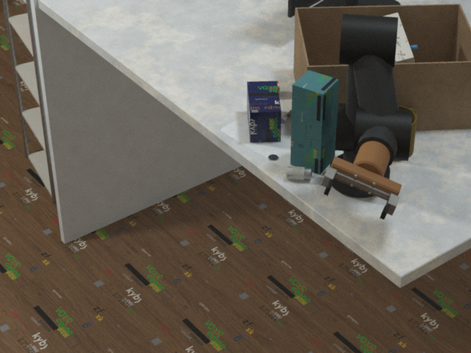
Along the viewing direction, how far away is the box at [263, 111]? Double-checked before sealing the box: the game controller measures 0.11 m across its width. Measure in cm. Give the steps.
Actual size ≈ 7.0 cm
Edges: (247, 112), (280, 111)
Size in the image = √((280 - 247)² + (112 - 111)²) = 33 px
Focal length ≈ 1130 px
Distance = focal length · actual size / size in the image = 1130 · 7.0 / 33 = 239.7 cm
